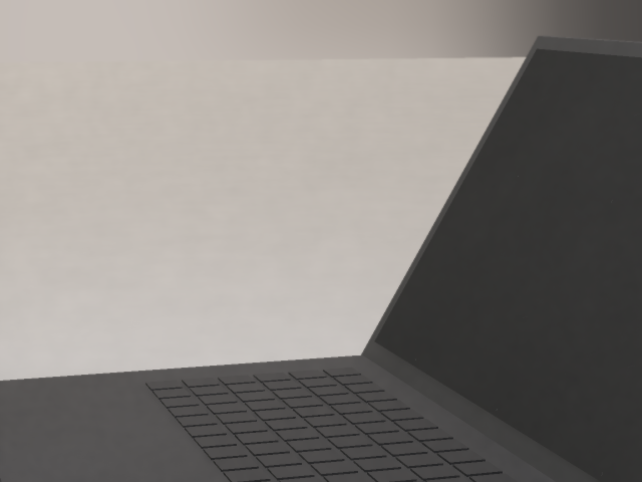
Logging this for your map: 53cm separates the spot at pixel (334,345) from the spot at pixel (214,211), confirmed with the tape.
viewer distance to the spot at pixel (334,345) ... 86cm.
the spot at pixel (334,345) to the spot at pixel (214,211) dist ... 53cm.
